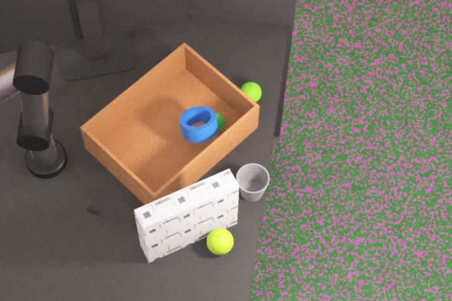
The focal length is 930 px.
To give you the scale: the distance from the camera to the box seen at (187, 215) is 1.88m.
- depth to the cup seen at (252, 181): 2.08m.
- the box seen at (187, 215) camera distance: 1.88m.
